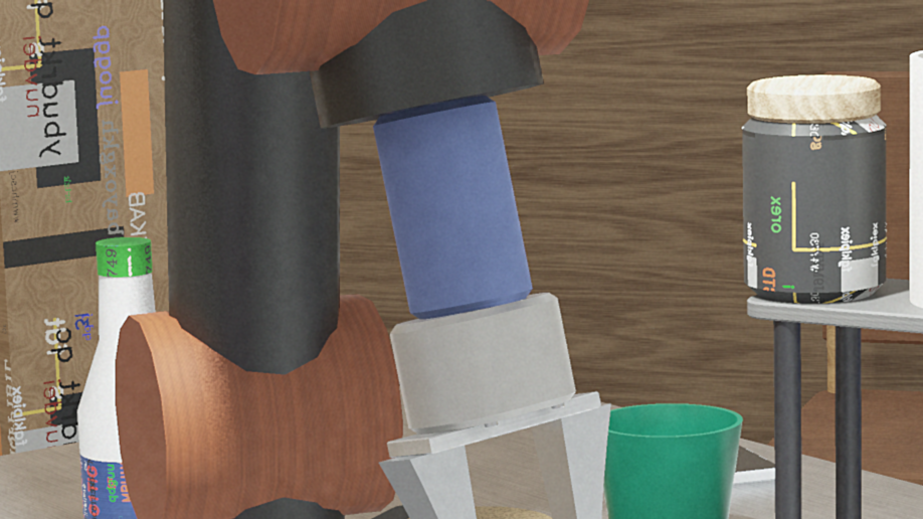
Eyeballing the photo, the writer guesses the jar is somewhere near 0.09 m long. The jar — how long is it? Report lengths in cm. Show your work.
Depth ≈ 139.9 cm
Edges: (813, 75), (813, 303)
Size in the image = 303 - 75 = 228 px
Focal length ≈ 3070 px
Actual size = depth × size in the image / focal length = 139.9 × 228 / 3070 = 10.4 cm
